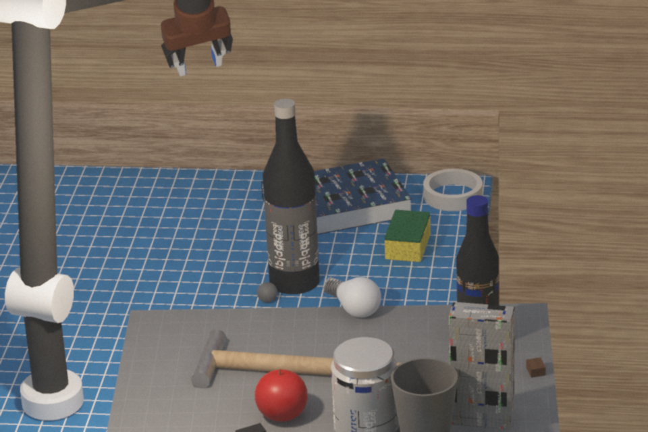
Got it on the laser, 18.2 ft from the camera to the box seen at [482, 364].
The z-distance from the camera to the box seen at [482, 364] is 18.2 ft.
